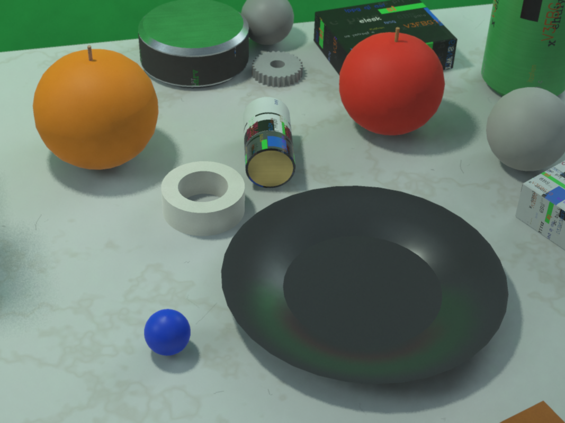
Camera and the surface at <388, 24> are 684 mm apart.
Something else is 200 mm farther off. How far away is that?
884 mm.

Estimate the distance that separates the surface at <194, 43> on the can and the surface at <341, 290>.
~220 mm.

